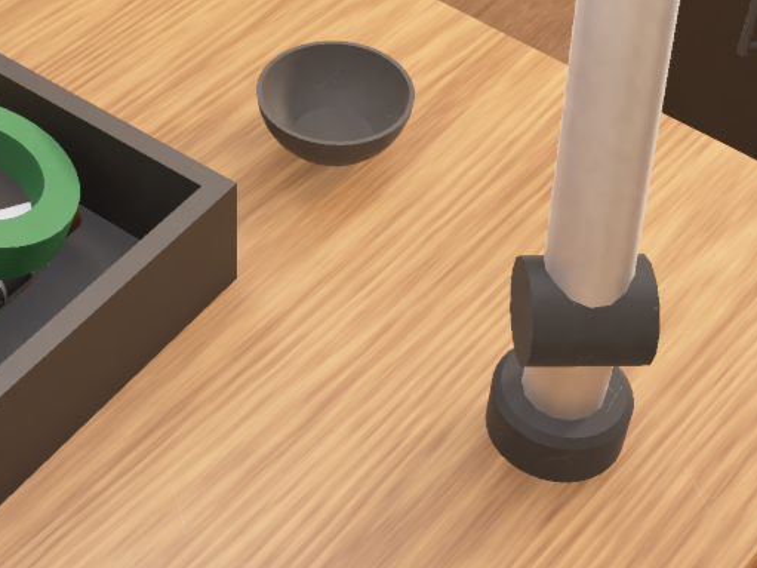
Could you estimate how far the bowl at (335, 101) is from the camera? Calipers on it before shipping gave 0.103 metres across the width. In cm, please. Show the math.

Actual span ≈ 10.3 cm (as stated)
Endpoints: (258, 103), (412, 103)
Apparent span = 412 − 258 = 154 px
Focal length ≈ 1510 px
Distance = focal length × actual span ÷ apparent span = 1510 × 10.3 ÷ 154 = 101.0 cm
